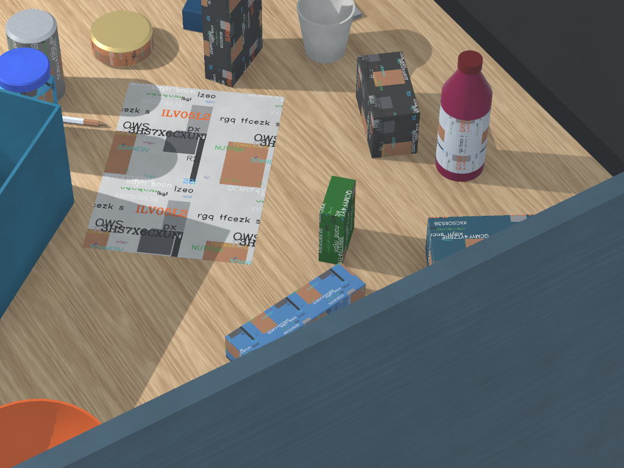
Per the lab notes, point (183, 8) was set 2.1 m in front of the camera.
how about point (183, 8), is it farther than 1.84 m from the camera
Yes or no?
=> yes
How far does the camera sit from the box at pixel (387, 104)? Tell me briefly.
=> 1.94 m from the camera.
